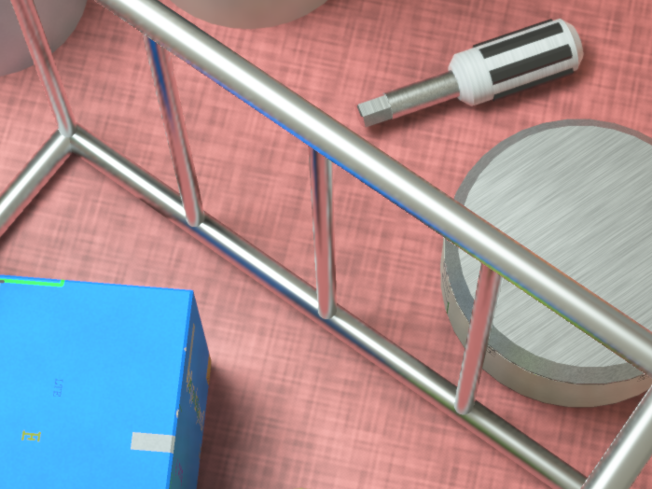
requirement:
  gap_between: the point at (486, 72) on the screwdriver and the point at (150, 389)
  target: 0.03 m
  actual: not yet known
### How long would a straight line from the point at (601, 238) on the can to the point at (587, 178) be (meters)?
0.02

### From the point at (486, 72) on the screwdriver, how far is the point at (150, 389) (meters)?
0.16

